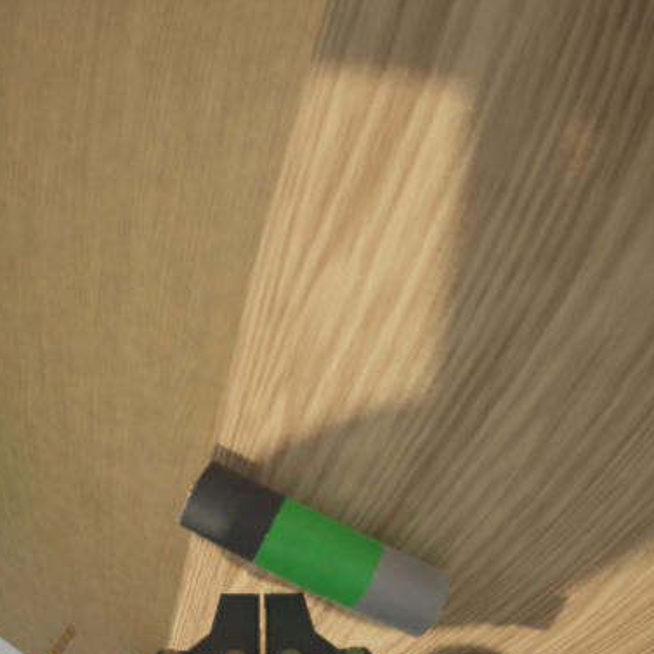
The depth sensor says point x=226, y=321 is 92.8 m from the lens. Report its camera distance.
I think there's been a mix-up: it looks like 92.8 centimeters, not 92.8 m.
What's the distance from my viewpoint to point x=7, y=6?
Approx. 72.4 centimeters.
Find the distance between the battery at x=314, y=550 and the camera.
Approx. 10.4 centimeters.
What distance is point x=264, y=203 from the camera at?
Approx. 80.1 centimeters.
